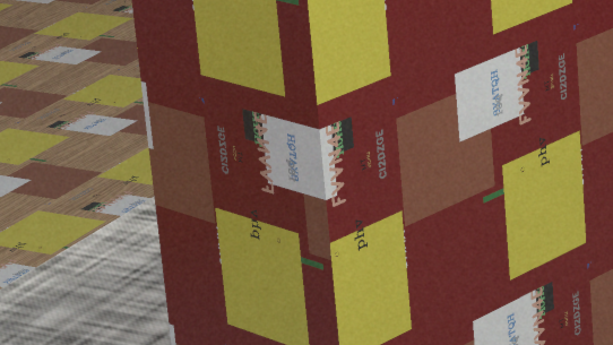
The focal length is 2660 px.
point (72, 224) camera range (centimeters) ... 272
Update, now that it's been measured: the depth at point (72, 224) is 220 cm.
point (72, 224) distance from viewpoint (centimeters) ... 220
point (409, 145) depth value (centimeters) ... 52.1
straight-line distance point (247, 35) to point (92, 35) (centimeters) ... 218.8
